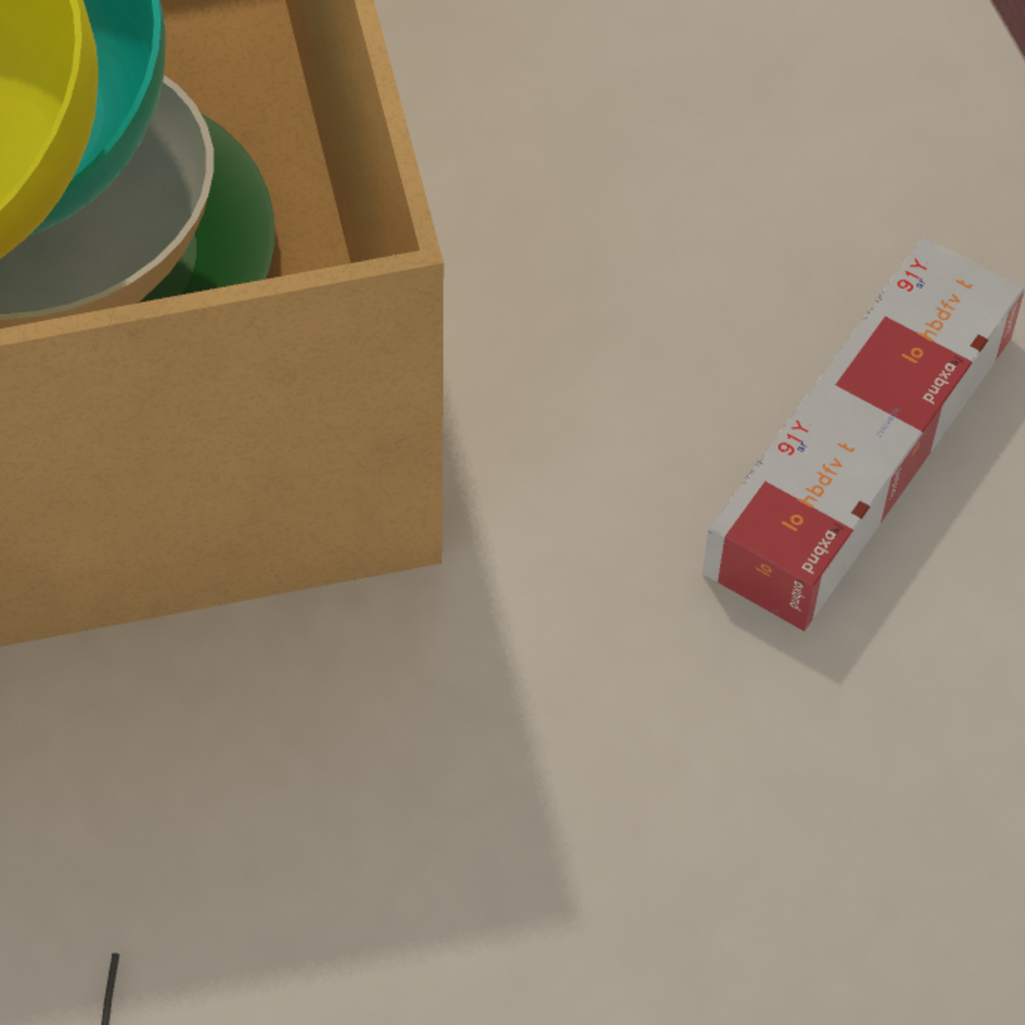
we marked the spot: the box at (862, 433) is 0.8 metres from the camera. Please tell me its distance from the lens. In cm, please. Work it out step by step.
Distance = 80.0 cm (as stated)
No estimate is needed, so the answer is 80.0 cm.
